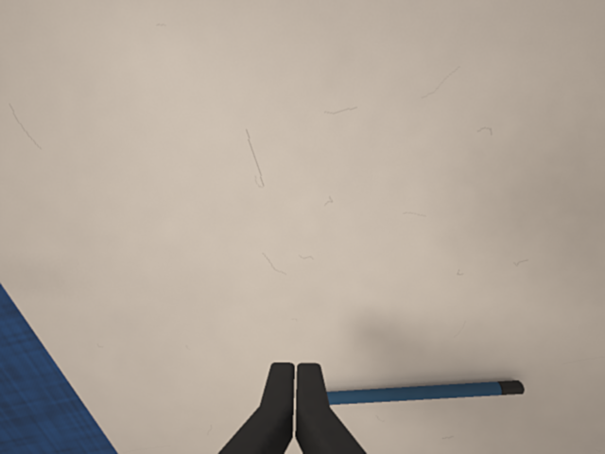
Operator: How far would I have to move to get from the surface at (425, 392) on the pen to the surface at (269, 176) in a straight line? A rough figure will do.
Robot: Straight line: 6 in.
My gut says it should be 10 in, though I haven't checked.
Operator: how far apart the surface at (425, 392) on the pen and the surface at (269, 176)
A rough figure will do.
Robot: About 6 in.
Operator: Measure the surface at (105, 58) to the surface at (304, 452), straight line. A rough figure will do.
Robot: Around 7 in, point to point.
